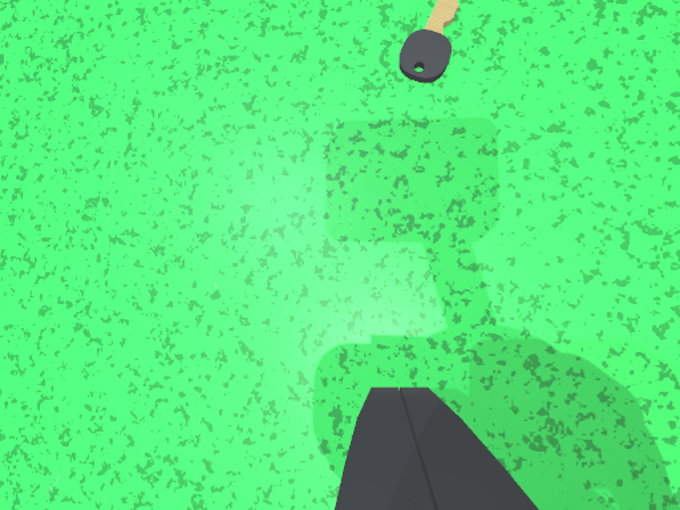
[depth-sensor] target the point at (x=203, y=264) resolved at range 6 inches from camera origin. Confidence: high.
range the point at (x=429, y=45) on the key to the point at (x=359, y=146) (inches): 2
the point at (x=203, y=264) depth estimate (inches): 6
